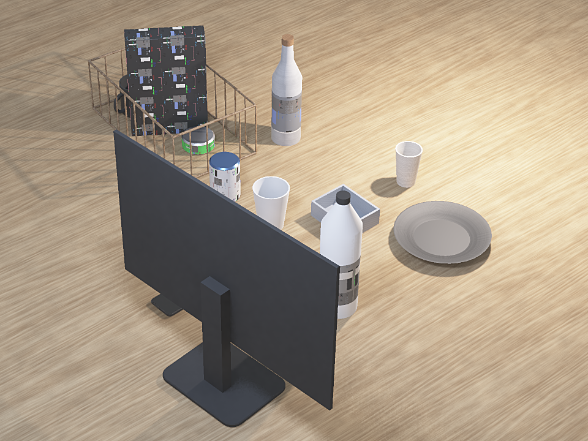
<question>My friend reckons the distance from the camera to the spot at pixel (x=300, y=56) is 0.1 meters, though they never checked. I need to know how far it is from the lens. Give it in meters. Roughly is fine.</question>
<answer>3.7 meters.</answer>
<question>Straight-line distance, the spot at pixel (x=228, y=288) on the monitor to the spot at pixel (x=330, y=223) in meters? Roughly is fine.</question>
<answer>0.3 meters.</answer>
